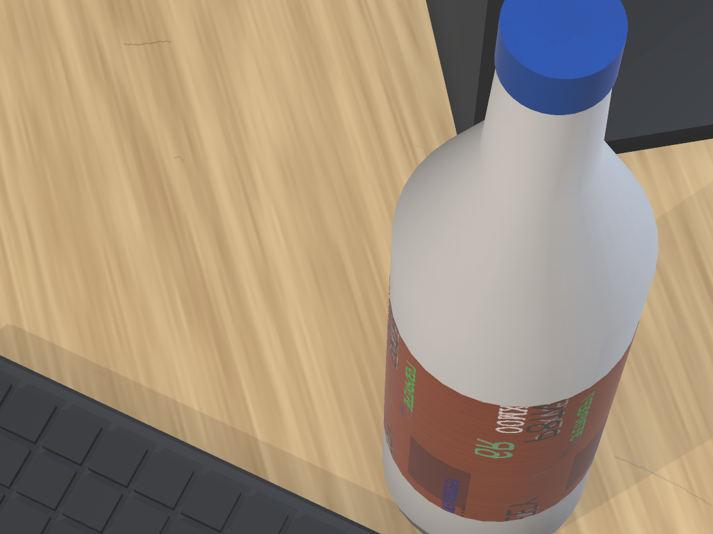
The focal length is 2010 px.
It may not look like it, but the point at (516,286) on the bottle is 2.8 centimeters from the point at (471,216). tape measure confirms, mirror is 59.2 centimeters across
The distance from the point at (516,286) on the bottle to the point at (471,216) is 2.8 centimeters.
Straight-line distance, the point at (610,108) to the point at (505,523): 22.5 centimeters.
